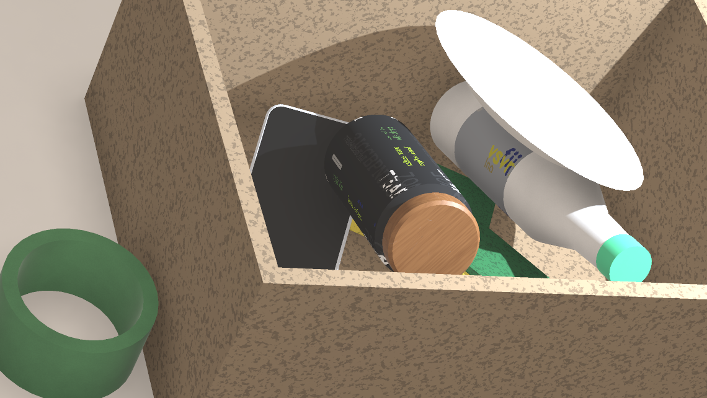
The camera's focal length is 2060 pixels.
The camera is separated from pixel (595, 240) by 129 centimetres.
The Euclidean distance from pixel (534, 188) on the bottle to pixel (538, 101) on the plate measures 7 centimetres.
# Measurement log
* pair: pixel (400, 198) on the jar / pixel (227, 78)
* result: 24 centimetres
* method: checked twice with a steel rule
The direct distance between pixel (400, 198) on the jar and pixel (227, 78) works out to 24 centimetres.
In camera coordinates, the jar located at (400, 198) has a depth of 118 centimetres.
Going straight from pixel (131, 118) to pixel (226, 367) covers 22 centimetres.
